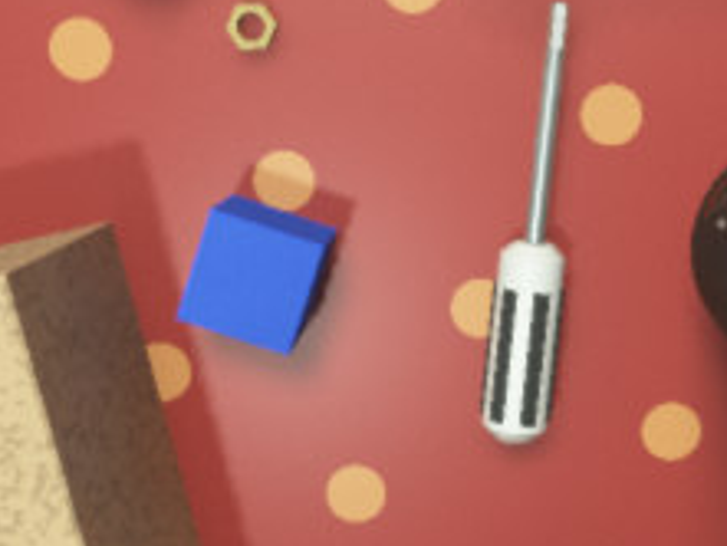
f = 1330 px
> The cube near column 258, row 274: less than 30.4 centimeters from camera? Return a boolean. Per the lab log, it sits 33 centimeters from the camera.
False
